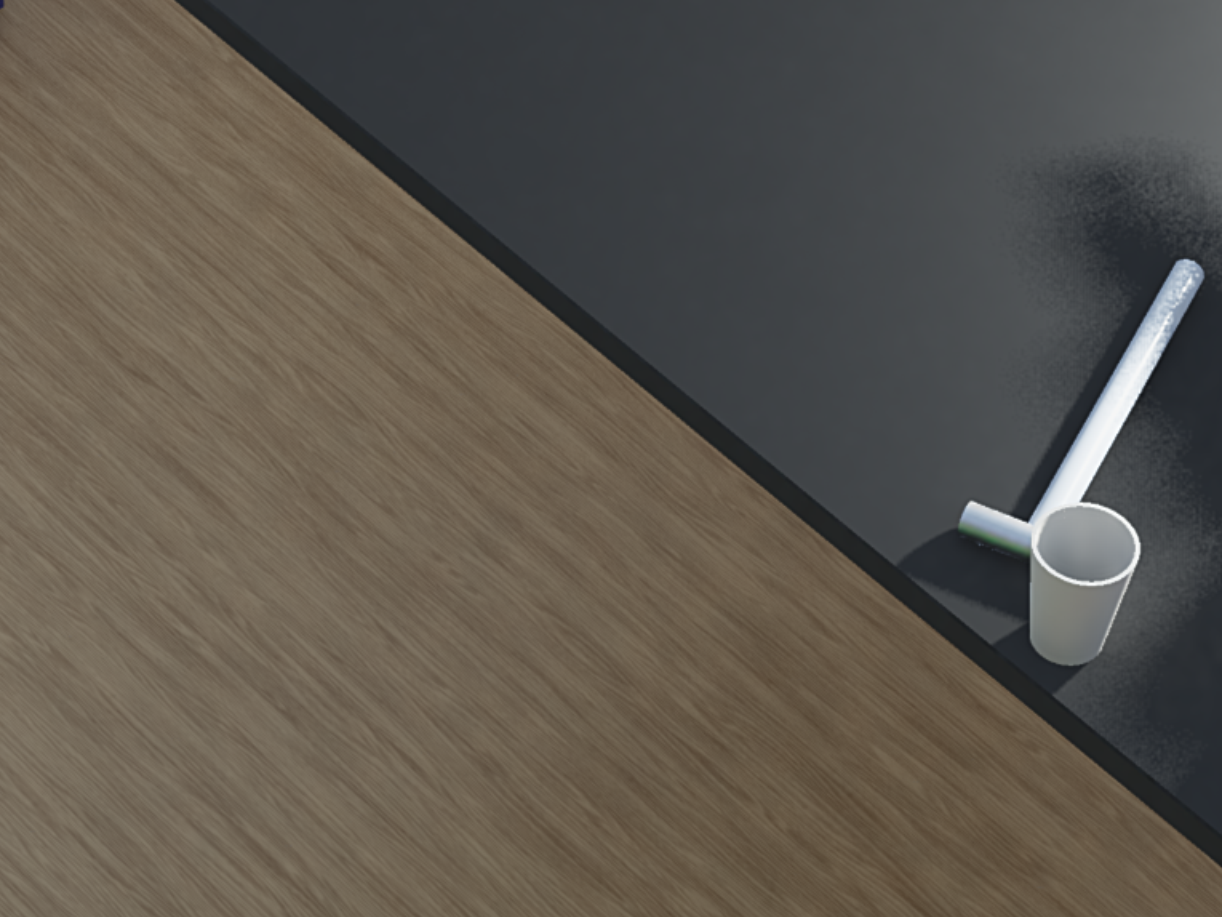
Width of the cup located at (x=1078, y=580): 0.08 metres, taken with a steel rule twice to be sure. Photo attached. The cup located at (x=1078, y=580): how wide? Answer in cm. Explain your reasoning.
Physical size = 8.0 cm (as stated)
So the width is 8.0 cm.
